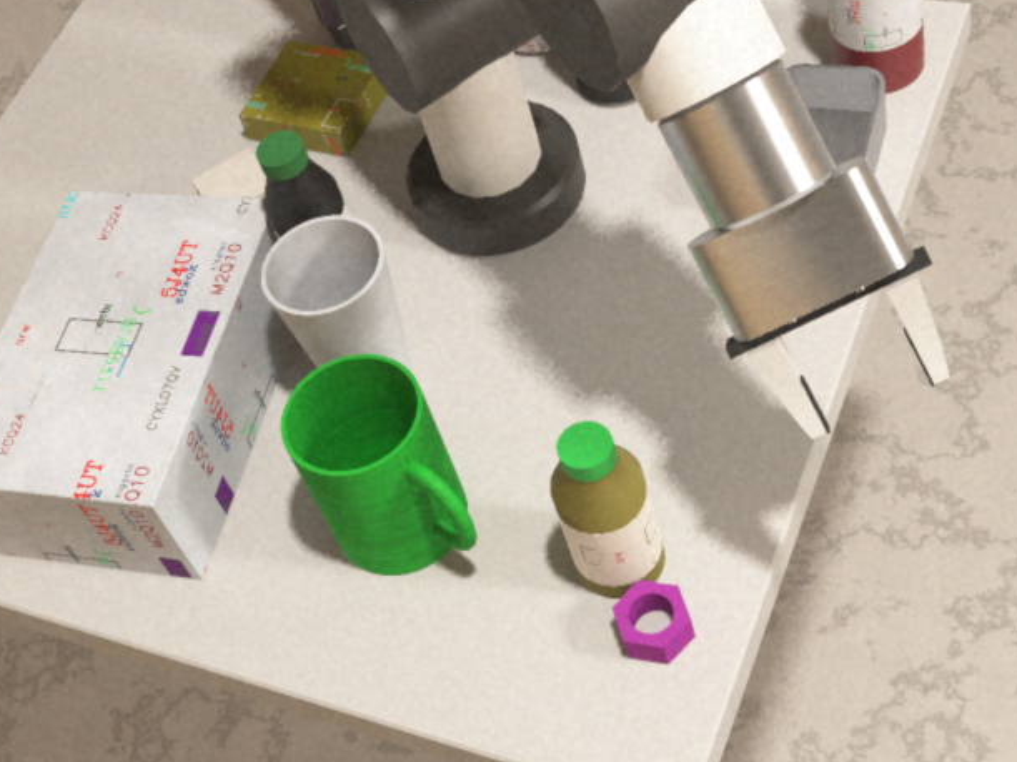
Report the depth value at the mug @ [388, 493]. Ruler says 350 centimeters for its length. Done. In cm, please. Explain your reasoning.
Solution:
350 centimeters can't be right, so I'll go by the picture.
Real span ≈ 13.3 cm
Edge pixels: (330, 363), (417, 570)
Span in the image = √((417 − 330)² + (570 − 363)²) = 225 px
Focal length ≈ 1740 px
Distance = focal length × real span / span in the image = 1740 × 13.3 / 225 = 102.9 cm
